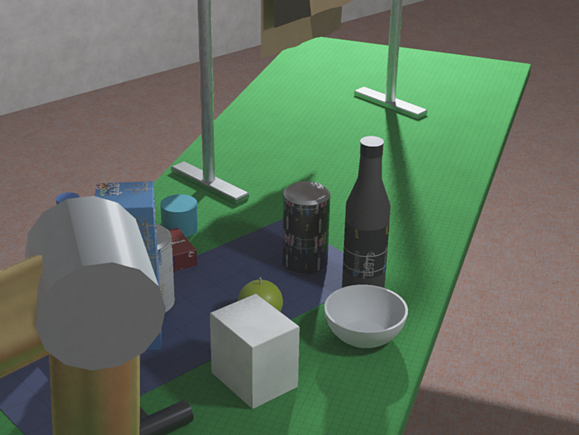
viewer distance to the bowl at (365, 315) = 1.363 m
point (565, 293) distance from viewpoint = 2.908 m
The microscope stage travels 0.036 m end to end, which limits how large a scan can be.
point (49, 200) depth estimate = 3.336 m
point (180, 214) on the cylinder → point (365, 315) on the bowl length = 0.341 m
